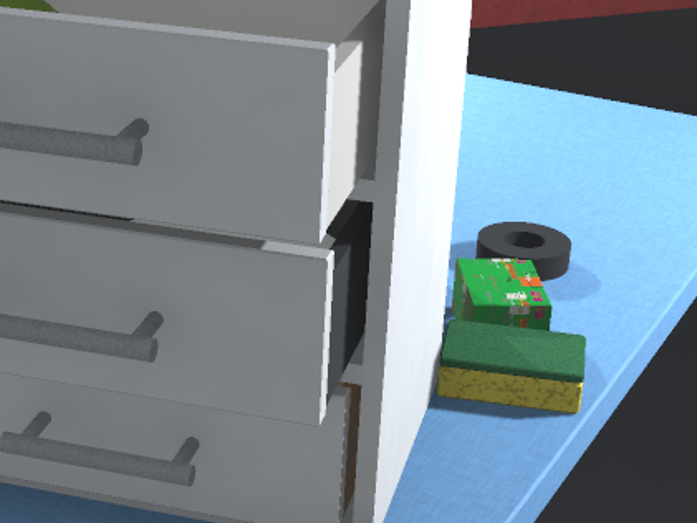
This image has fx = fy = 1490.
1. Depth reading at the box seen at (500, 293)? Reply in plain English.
It's 100.8 cm away.
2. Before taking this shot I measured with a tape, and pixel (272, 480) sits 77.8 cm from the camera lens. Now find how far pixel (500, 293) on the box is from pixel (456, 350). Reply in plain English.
I get 7.2 cm.
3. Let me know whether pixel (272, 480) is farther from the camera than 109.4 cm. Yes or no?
no
